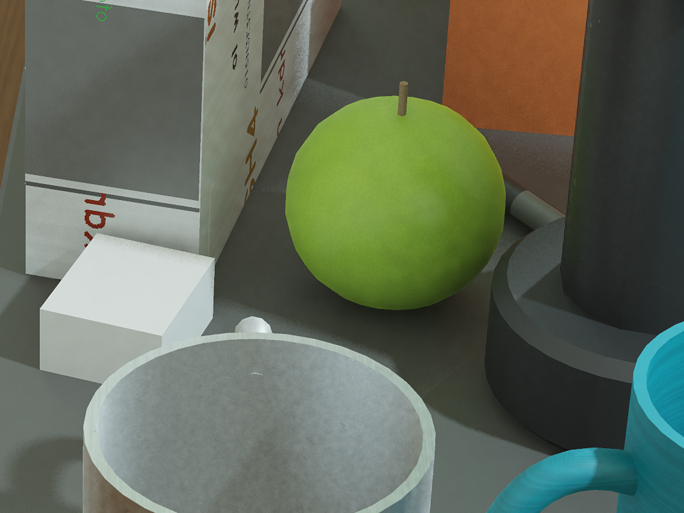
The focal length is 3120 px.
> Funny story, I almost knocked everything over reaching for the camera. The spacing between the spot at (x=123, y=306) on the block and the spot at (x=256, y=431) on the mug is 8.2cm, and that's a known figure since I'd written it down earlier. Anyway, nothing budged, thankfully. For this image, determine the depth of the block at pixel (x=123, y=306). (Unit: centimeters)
67.8
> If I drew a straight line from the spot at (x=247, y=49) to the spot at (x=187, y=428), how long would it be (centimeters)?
14.5
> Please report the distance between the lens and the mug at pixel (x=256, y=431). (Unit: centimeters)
60.5
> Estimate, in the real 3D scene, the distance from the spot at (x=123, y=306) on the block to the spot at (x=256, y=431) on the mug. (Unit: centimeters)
8.2
